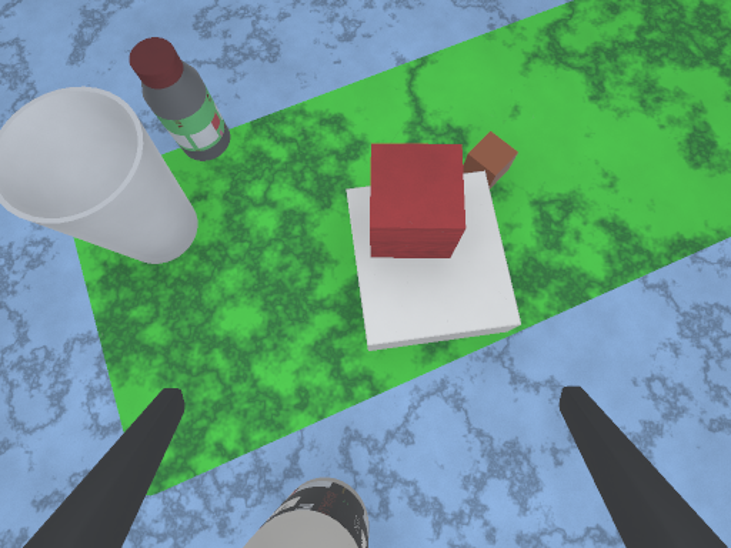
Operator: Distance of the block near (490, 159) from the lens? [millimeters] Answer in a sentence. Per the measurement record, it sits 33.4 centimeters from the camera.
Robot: I'll go with the given 334 mm.
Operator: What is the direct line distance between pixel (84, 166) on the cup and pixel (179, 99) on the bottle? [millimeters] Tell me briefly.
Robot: Straight line: 79 mm.
